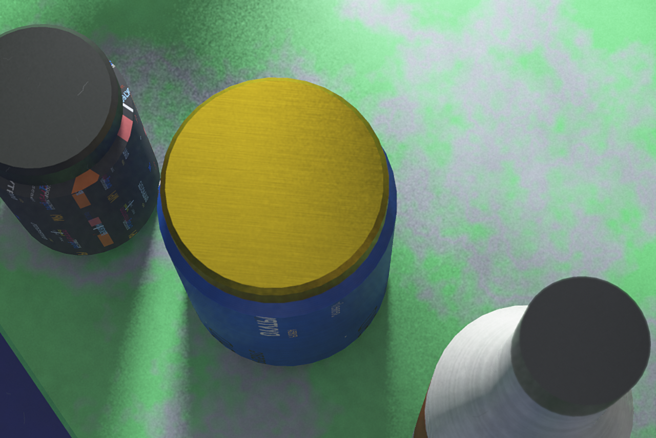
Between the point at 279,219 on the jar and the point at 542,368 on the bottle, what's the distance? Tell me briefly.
About 0.153 meters, straight-line.
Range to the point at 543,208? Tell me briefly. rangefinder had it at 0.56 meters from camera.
Using the given value, 0.56 meters.
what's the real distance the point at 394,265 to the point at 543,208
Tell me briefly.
Straight line: 0.066 meters.
